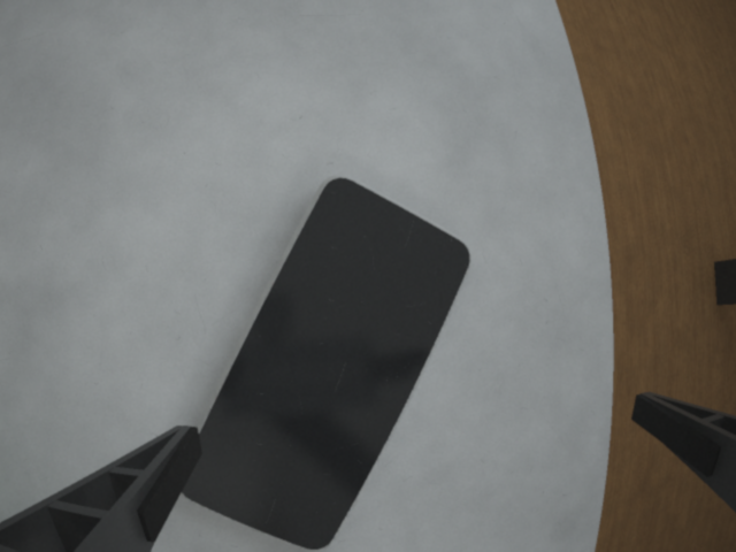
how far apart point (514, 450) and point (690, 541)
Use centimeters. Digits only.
182.8
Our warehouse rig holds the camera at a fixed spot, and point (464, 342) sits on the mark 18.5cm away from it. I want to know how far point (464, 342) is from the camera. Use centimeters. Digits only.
18.5
